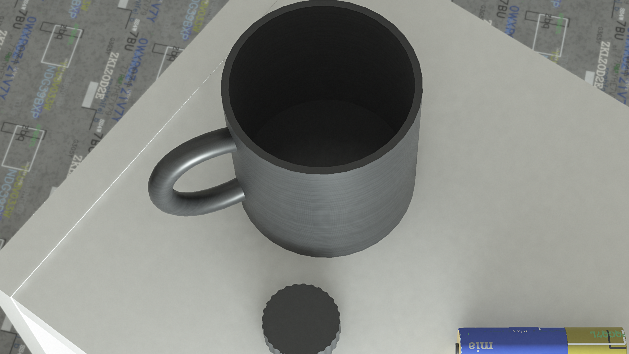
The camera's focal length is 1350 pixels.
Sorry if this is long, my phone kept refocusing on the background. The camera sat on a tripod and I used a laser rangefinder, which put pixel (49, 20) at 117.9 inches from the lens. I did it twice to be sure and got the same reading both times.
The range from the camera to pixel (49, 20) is 117.9 inches.
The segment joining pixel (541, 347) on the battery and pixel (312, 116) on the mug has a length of 7.4 inches.
